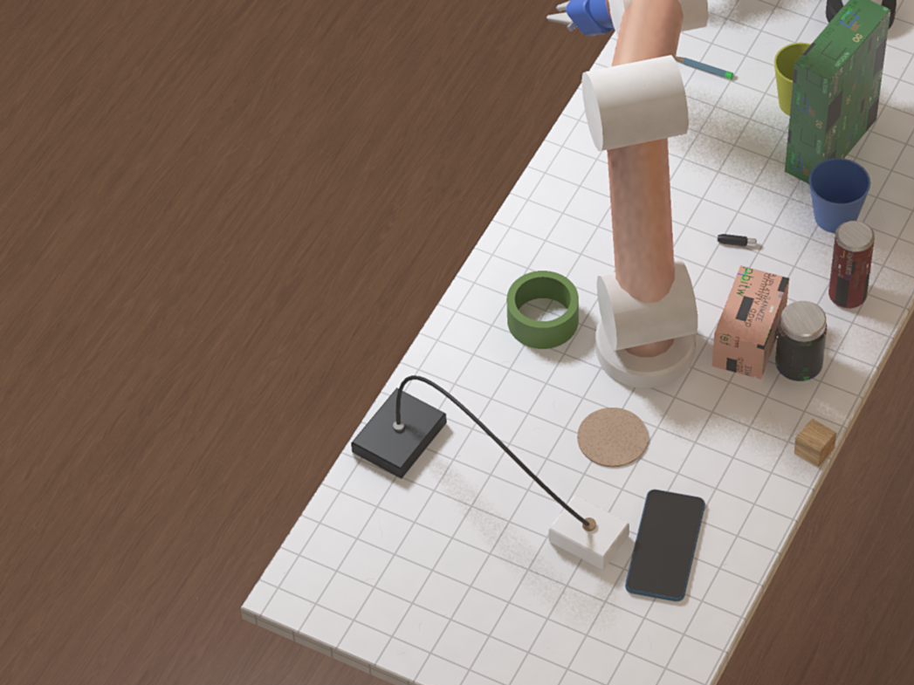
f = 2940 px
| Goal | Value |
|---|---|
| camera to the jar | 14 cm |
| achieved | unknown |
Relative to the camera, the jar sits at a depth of 387 cm.
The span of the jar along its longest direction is 11 cm.
